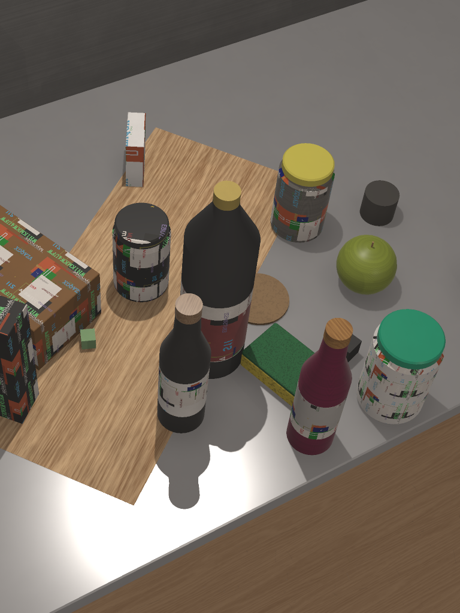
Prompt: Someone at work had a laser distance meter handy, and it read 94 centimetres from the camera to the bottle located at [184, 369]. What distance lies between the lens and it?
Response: The camera is 94 centimetres from the bottle located at [184, 369].

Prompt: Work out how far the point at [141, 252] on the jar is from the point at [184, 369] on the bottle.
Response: It comes to 16.4 centimetres.

